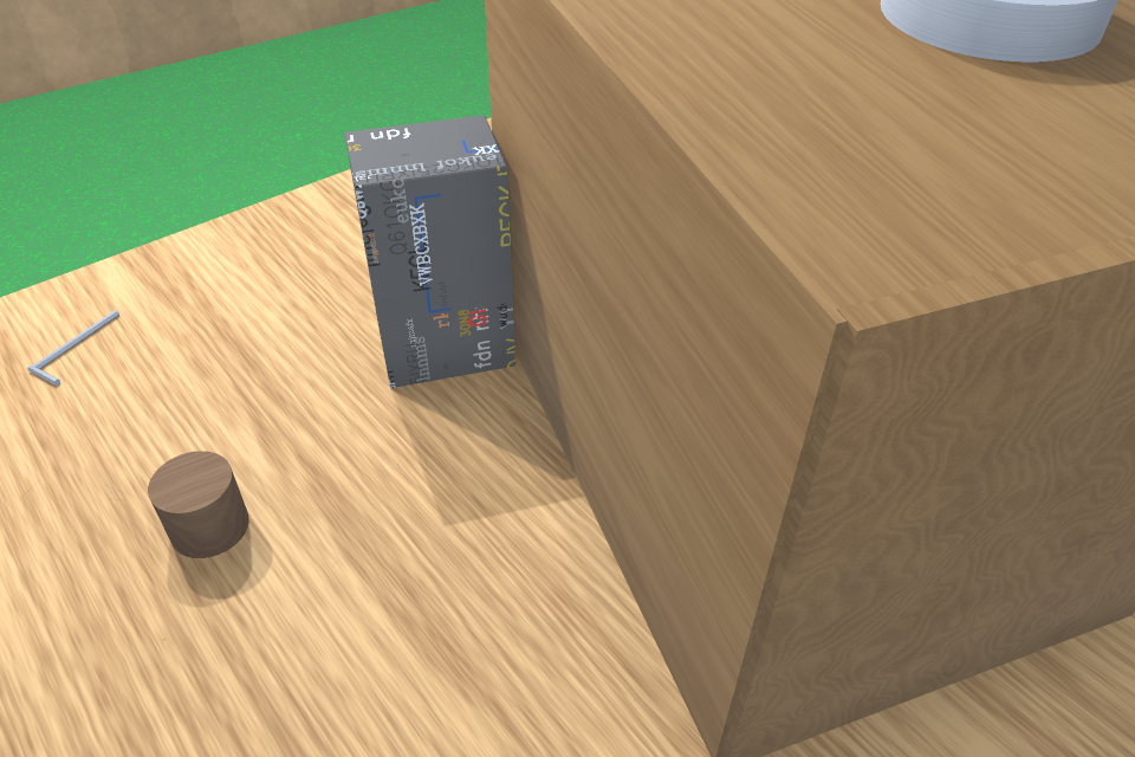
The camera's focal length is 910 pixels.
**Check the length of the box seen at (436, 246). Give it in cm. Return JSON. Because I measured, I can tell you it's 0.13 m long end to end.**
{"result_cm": 13}

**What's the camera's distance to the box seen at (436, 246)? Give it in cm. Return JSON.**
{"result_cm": 42.7}

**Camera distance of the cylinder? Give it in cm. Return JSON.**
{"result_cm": 38.4}

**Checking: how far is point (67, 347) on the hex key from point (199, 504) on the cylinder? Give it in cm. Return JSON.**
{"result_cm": 17.9}

